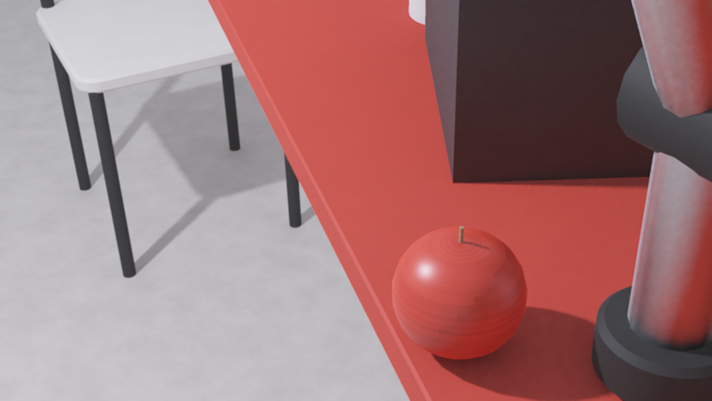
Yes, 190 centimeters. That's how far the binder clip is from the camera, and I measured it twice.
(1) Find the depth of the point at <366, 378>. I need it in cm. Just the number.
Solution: 182.2
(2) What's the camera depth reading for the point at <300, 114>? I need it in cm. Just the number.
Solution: 84.6
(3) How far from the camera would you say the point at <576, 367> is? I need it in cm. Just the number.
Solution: 58.2
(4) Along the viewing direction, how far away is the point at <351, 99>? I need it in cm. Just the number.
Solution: 86.6
